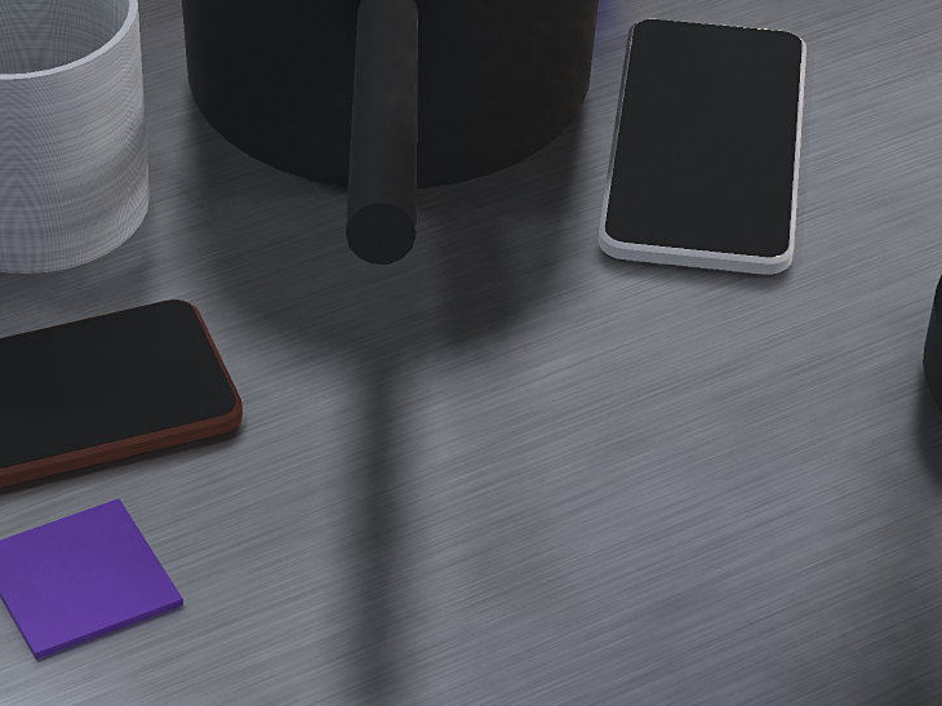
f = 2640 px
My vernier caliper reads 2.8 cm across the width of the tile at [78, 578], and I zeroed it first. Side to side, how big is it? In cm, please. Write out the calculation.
Real span = 2.8 cm (your figure)
So the width is 2.8 cm.
